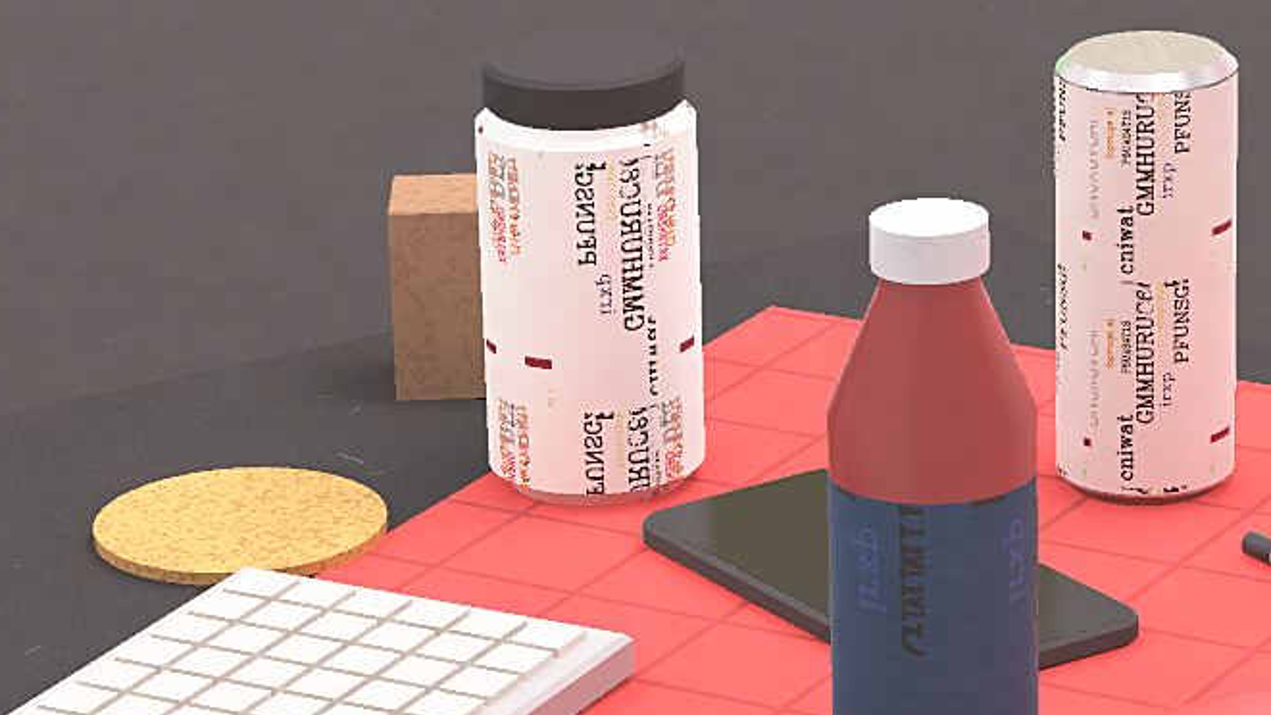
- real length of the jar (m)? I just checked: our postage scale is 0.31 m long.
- 0.14 m
